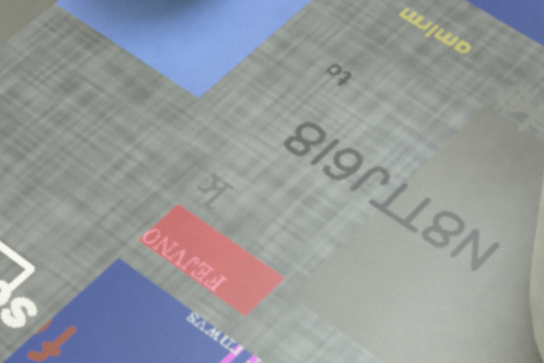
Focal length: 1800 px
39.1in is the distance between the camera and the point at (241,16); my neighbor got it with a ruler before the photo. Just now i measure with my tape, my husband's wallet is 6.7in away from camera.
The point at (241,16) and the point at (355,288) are 7.5in apart.
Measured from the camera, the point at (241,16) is 39.1in away.
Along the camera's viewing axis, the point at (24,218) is 35.8in out.
